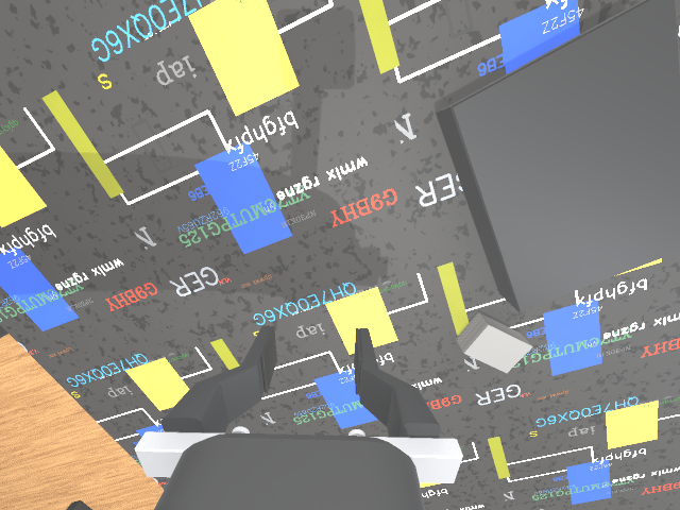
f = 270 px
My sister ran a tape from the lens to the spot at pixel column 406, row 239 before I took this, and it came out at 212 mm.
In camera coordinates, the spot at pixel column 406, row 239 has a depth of 212 mm.
